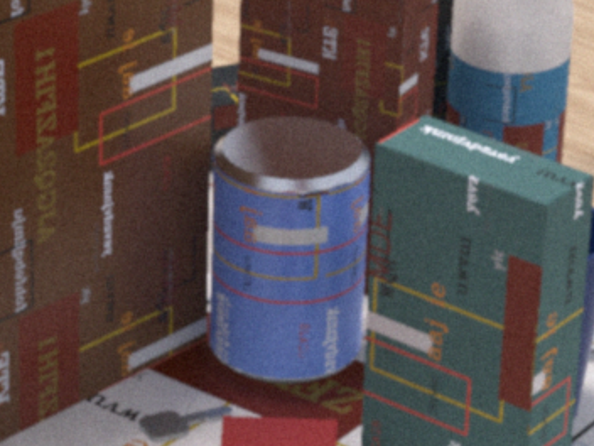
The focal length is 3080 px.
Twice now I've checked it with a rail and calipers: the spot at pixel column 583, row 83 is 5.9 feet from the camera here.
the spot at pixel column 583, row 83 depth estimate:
5.9 feet
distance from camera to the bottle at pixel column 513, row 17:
5 feet
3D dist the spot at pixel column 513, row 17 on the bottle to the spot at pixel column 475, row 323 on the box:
0.8 feet
